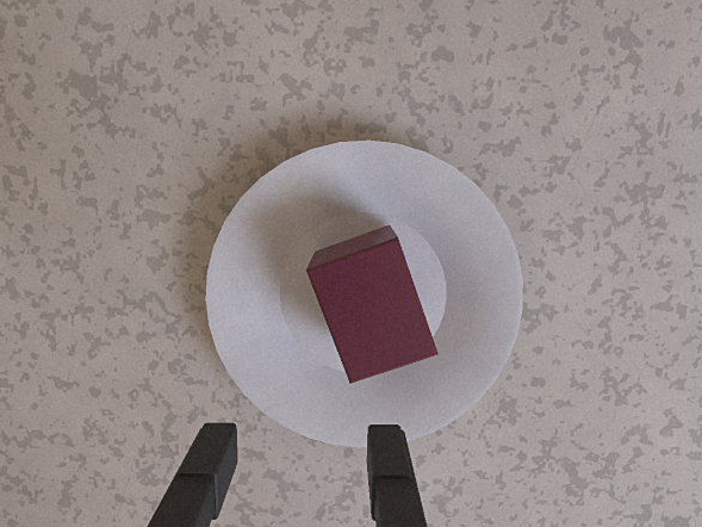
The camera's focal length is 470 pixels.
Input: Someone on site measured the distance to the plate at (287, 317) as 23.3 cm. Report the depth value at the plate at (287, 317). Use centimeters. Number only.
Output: 23.3
